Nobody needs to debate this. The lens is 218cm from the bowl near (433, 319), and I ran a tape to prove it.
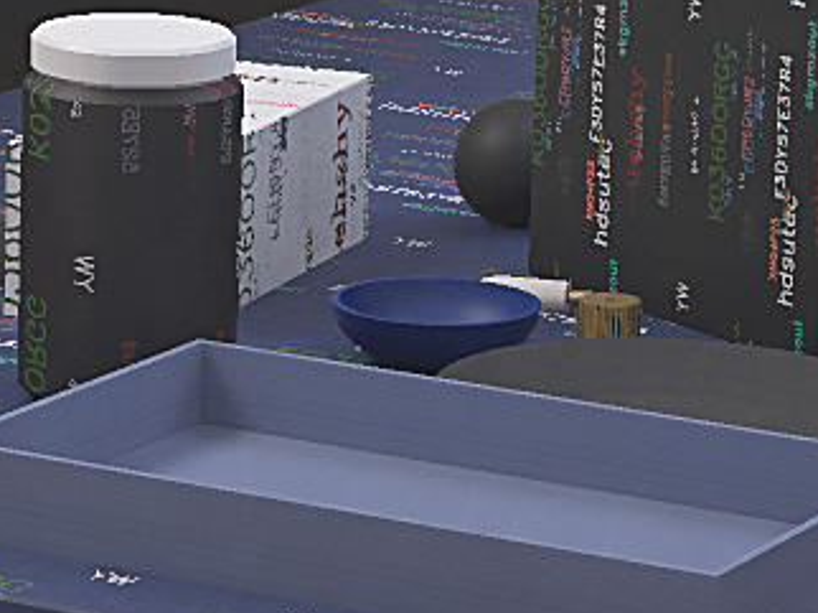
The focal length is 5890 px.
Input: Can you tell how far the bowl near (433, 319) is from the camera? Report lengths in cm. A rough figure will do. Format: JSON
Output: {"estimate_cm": 218}
